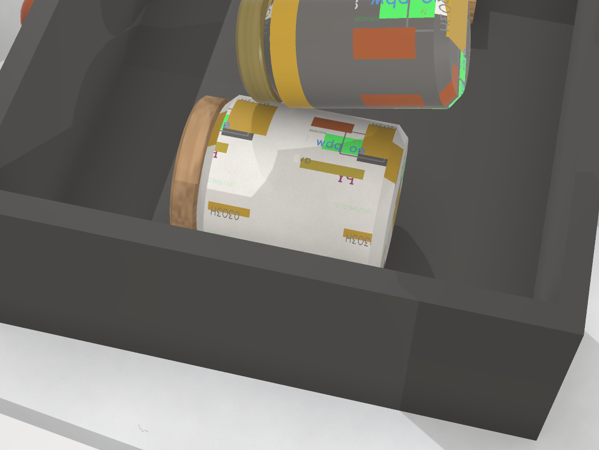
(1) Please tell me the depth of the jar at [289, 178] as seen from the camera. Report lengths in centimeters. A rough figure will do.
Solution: 59 centimeters
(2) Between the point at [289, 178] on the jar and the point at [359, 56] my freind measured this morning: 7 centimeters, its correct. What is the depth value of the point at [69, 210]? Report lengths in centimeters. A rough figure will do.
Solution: 52 centimeters
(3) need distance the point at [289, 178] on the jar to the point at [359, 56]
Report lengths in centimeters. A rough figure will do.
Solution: 7 centimeters
